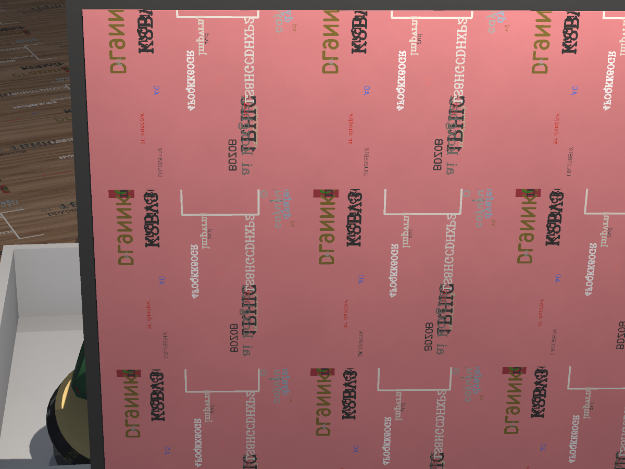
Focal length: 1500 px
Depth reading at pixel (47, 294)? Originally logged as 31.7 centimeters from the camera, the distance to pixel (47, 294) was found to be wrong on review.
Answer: 144.3 centimeters
